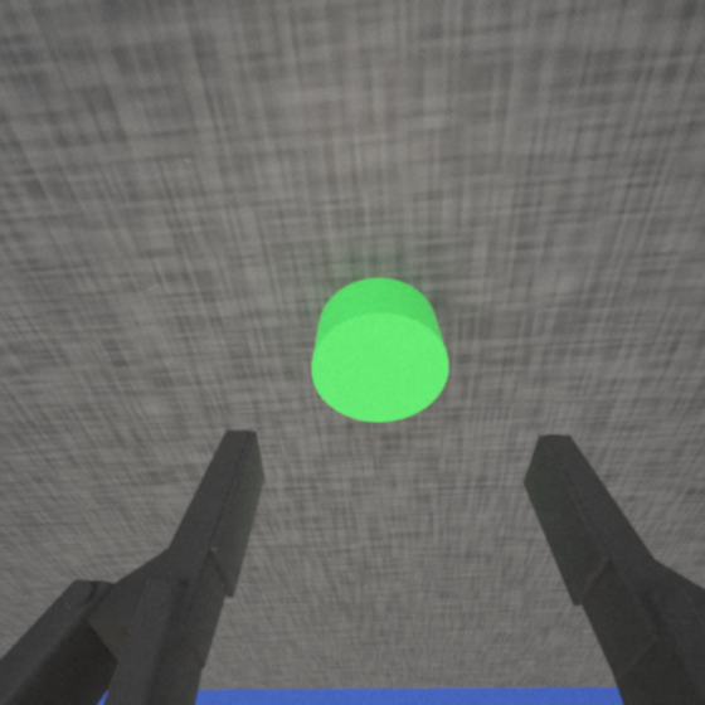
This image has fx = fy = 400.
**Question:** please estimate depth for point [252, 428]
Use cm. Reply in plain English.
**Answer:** 21 centimeters or so.

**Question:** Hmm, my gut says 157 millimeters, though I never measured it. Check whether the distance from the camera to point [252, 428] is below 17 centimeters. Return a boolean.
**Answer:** False

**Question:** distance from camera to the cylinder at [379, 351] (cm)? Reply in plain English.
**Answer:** That's 14.5 centimeters.

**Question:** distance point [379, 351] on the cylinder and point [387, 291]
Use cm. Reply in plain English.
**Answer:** About 2.4 centimeters, straight-line.

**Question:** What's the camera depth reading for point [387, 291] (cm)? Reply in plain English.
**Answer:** It's 15 centimeters away.

